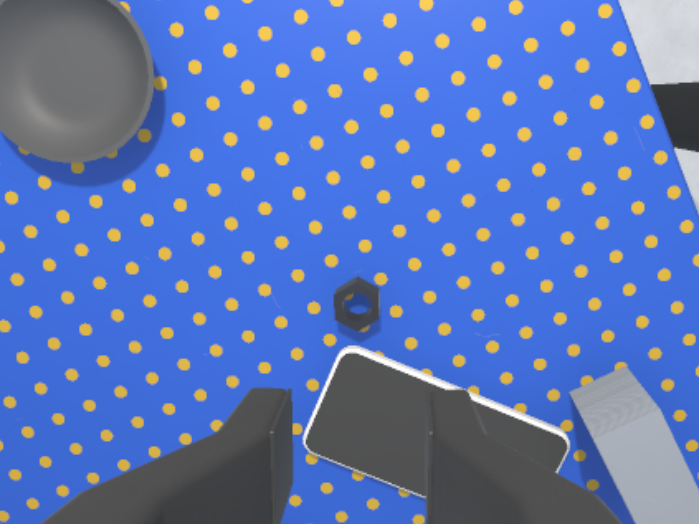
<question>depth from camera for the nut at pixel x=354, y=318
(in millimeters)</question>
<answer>395 mm</answer>
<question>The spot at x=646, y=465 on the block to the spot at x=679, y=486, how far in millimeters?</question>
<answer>22 mm</answer>
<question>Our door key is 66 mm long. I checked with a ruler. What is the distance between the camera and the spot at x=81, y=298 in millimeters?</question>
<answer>417 mm</answer>
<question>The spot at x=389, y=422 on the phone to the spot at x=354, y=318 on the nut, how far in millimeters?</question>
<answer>69 mm</answer>
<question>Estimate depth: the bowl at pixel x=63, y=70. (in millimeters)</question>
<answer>382 mm</answer>
